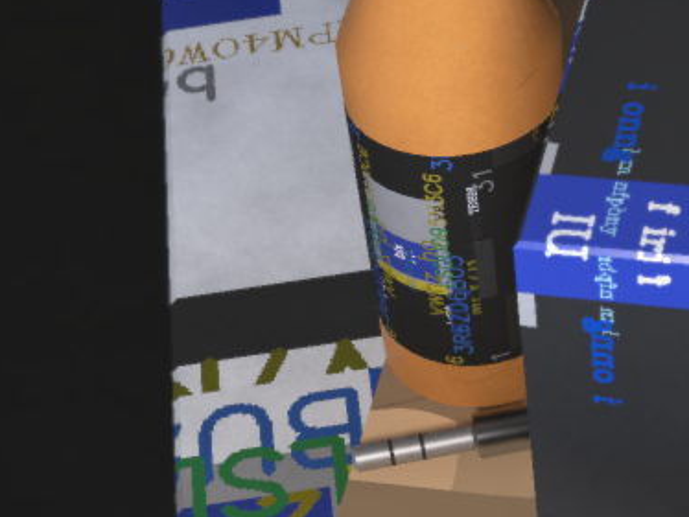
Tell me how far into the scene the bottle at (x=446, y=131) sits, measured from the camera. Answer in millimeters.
408 mm or so.
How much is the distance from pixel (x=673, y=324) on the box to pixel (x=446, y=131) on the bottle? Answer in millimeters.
approx 140 mm
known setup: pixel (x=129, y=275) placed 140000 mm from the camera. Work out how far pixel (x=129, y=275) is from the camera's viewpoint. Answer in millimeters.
I think there's been a mix-up: it looks like 1878 mm, not 140000 mm.
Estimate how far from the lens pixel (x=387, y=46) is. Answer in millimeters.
Its depth is about 404 mm.
